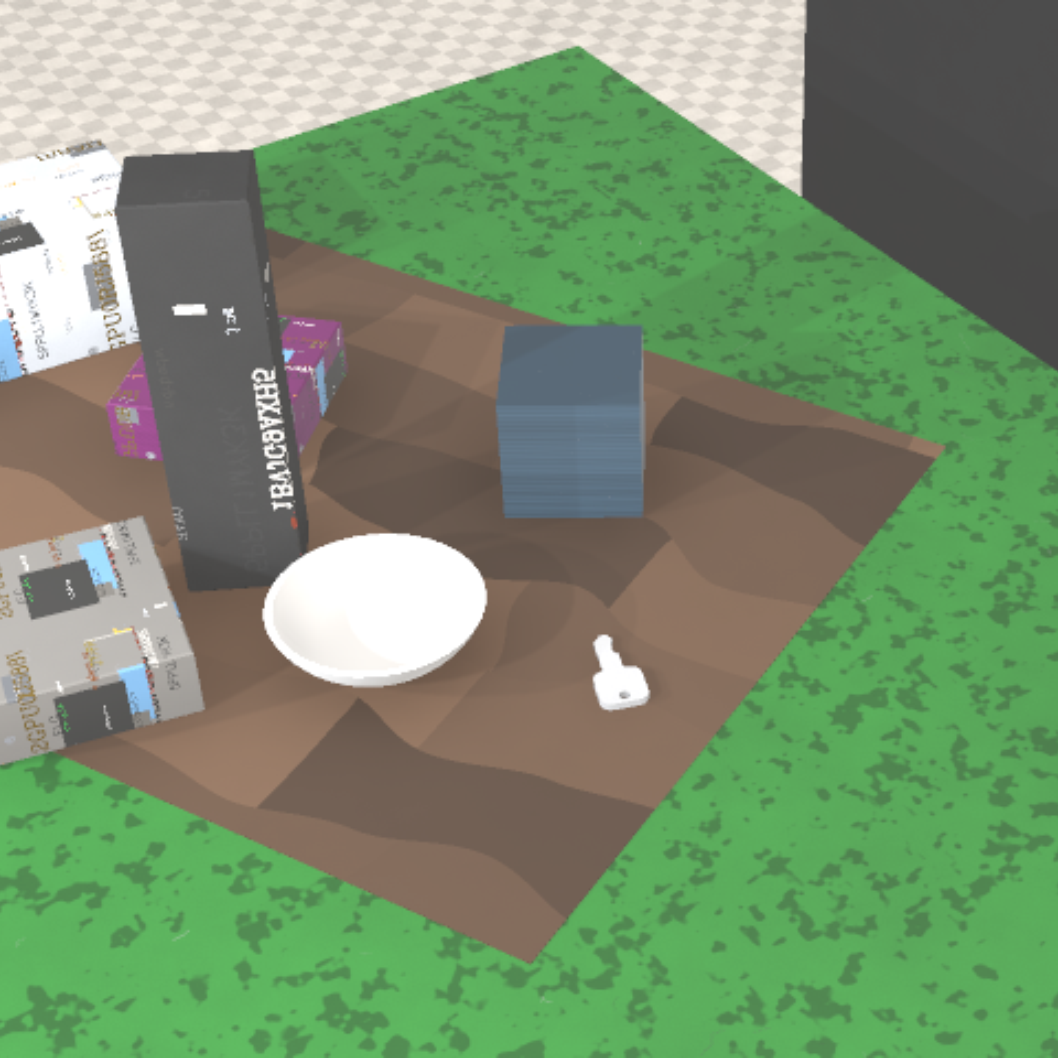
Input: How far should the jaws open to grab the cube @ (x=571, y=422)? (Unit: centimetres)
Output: roughly 5.6 cm
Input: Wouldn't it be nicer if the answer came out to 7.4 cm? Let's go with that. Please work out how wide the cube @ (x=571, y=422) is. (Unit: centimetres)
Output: roughly 5.6 cm
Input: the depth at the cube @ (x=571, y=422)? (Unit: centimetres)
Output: roughly 86.9 cm
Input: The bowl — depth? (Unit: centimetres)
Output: roughly 84.7 cm
